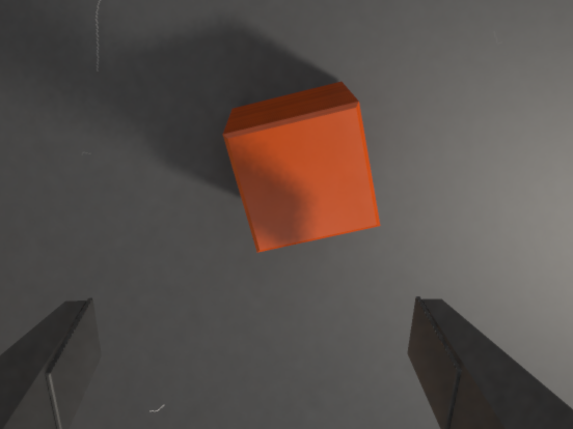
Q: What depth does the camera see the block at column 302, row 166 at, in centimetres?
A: 13 centimeters.
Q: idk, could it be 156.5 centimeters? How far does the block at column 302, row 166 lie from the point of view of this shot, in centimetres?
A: 13 centimeters.
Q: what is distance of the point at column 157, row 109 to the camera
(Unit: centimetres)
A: 15.8 centimeters.
